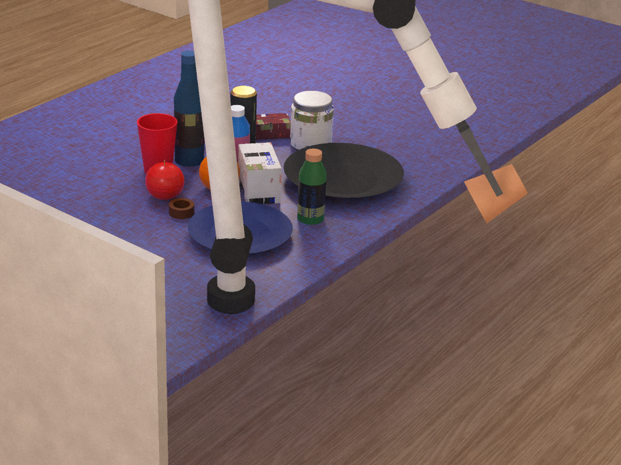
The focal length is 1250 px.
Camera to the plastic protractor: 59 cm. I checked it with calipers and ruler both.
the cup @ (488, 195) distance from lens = 191 cm
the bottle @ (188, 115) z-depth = 245 cm
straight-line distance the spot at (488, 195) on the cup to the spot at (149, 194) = 76 cm
